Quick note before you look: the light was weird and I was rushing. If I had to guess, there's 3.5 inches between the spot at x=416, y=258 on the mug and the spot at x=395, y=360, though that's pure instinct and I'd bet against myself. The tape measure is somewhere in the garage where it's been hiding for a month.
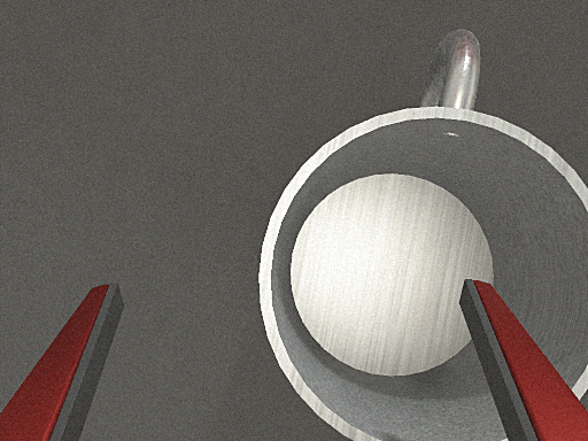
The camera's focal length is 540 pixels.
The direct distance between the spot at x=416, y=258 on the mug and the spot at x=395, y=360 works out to 1.7 inches.
